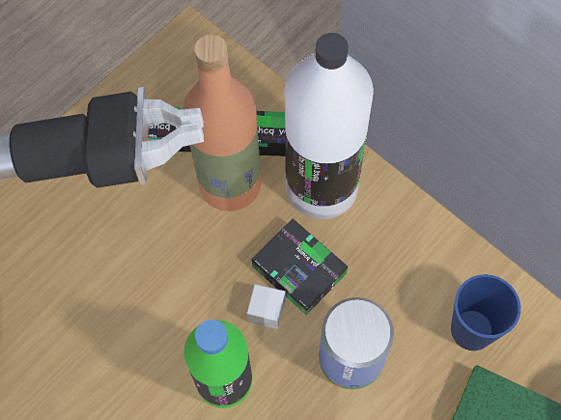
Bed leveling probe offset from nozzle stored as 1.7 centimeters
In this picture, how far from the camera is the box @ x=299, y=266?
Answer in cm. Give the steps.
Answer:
Physical size ≈ 9.1 cm
Edges: (270, 239), (328, 292)
Size in pixels = √((328 − 270)² + (292 − 239)²) = 79 px
Focal length ≈ 940 px
Depth = focal length × physical size / size in pixels = 940 × 9.1 / 79 = 108.3 cm
